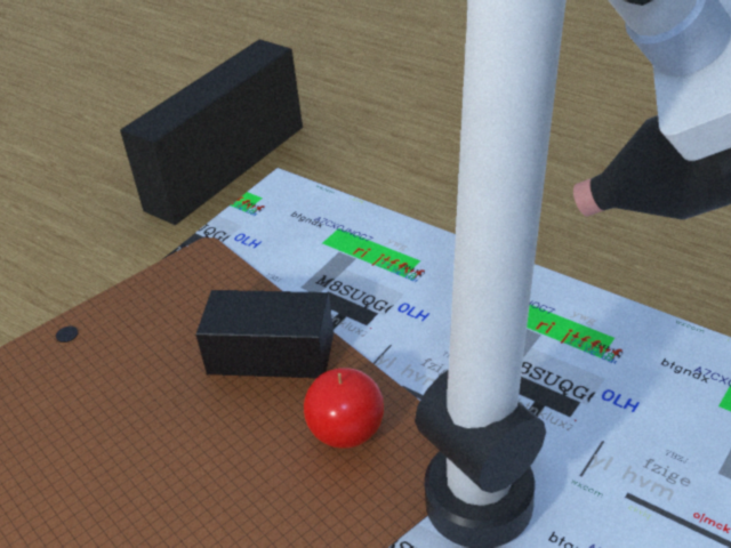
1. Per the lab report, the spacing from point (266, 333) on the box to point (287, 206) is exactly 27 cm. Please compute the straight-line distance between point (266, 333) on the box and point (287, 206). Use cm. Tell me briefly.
Based on your figure, 27 cm.
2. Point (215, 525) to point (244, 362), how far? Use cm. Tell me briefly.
Straight line: 16.2 cm.
